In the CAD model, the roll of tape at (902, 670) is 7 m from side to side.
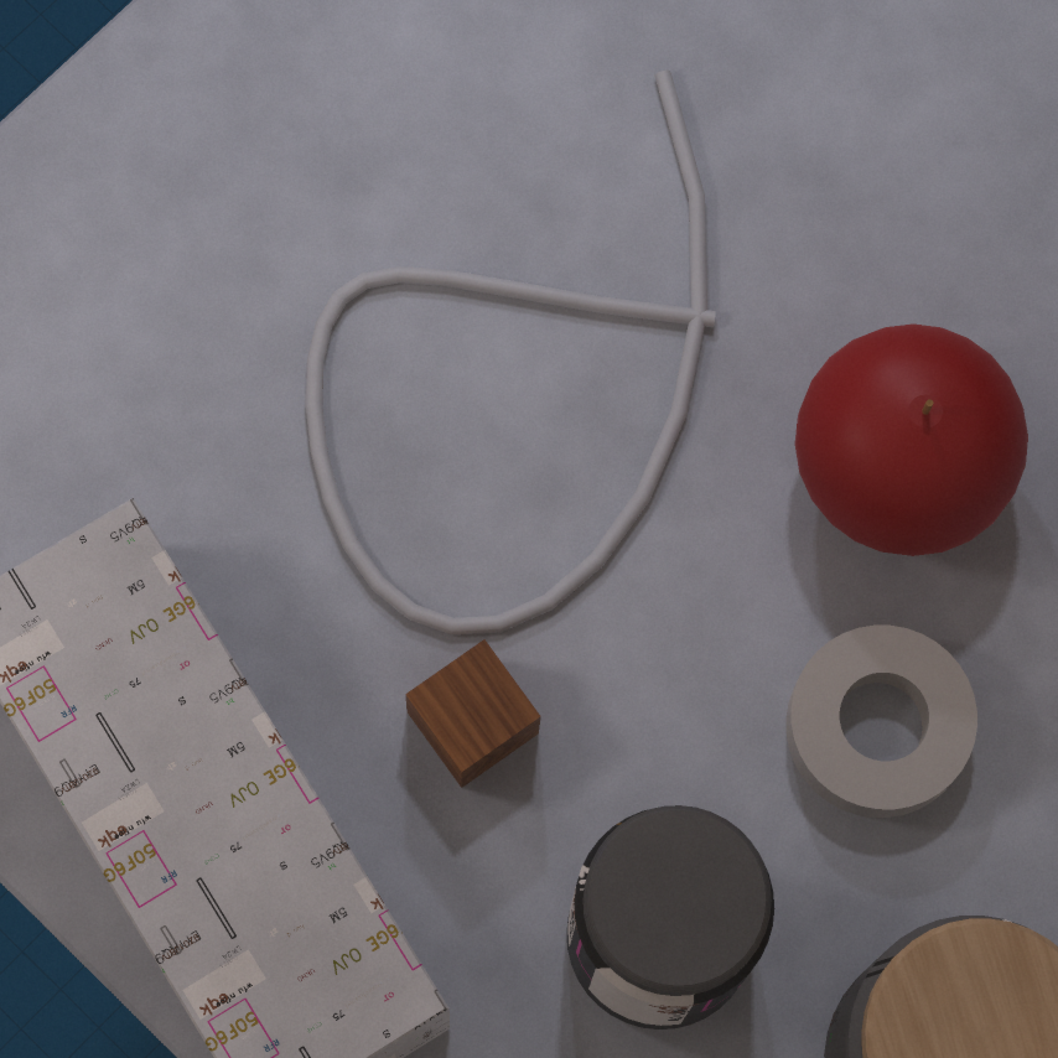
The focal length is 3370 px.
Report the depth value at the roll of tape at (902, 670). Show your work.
7 m can't be right, so I'll go by the picture.
True span ≈ 6.6 cm
Edge pixels: (798, 680), (965, 763)
Apparent span = √((965 - 798)² + (763 - 680)²) = 186 px
Depth = focal length × true span / apparent span = 3370 × 6.6 / 186 = 119.6 cm
